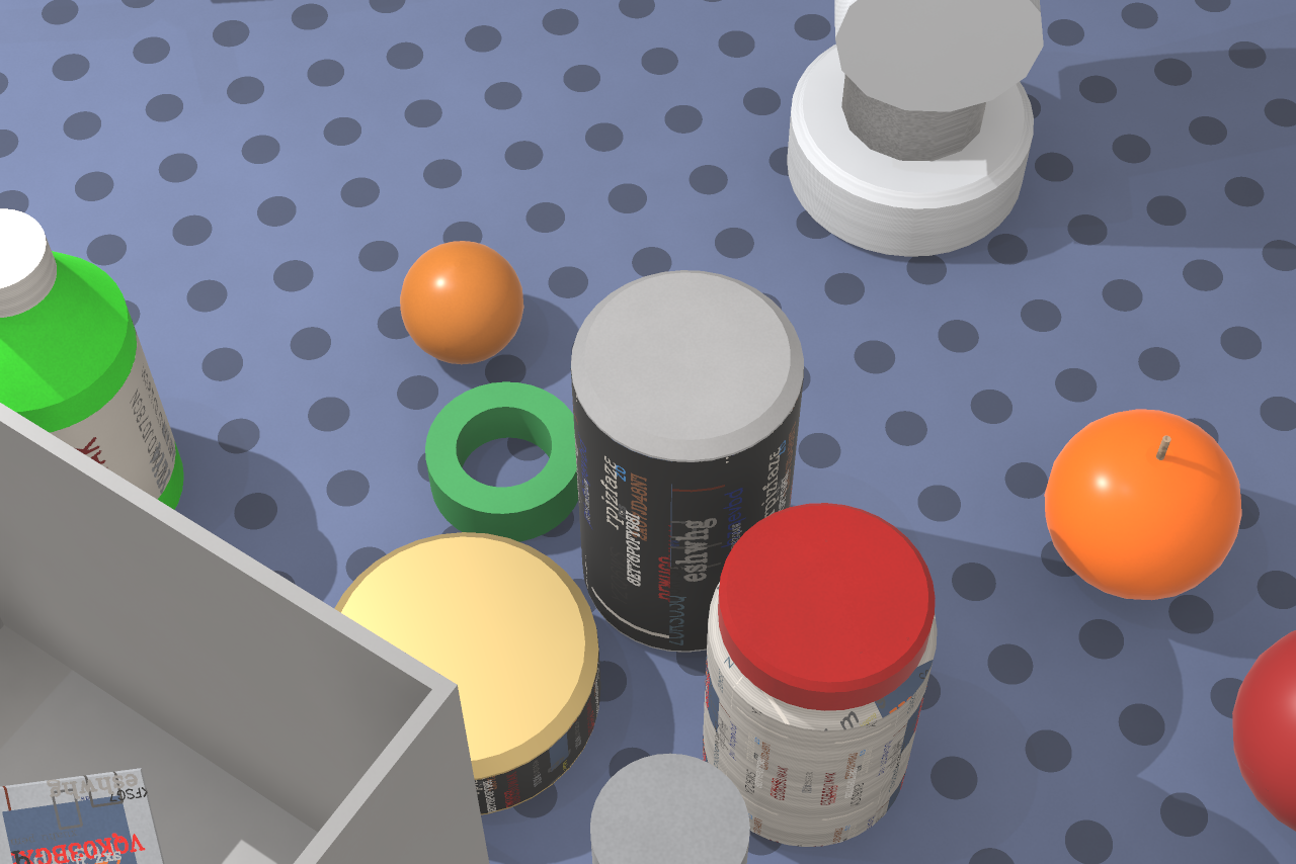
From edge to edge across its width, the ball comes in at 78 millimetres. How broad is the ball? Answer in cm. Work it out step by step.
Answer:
Physical span = 7.8 cm, as given
There's nothing to calculate: the width is 7.8 cm.
